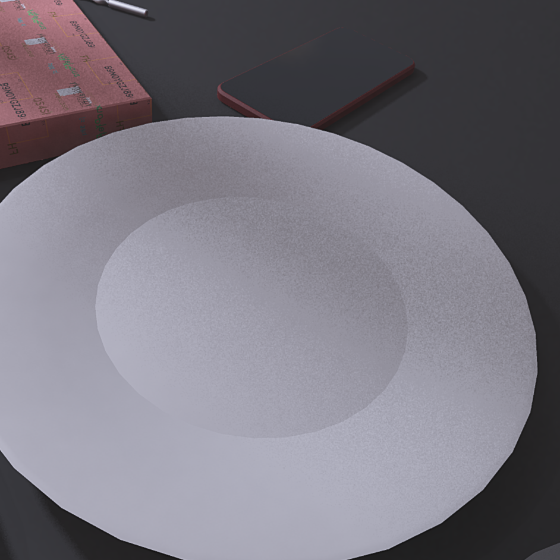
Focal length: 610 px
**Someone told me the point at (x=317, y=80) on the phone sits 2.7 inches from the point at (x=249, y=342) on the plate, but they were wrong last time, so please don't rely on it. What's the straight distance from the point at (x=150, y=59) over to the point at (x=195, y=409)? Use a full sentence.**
The segment joining the point at (x=150, y=59) and the point at (x=195, y=409) has a length of 11 inches.

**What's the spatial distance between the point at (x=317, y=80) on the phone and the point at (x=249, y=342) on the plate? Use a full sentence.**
The point at (x=317, y=80) on the phone and the point at (x=249, y=342) on the plate are 9 inches apart.

